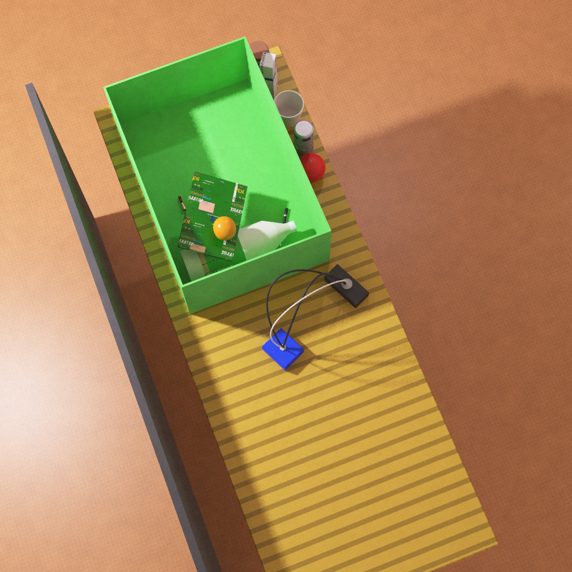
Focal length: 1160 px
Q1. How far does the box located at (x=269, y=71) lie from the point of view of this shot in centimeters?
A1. 312 centimetres

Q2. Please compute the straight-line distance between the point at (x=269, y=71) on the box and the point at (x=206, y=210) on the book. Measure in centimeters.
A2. 42 centimetres

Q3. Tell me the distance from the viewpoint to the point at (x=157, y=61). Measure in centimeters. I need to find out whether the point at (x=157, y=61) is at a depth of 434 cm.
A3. 413 centimetres

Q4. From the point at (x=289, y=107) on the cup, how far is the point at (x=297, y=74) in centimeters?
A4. 89 centimetres

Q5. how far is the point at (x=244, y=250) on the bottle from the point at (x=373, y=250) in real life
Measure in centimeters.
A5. 94 centimetres

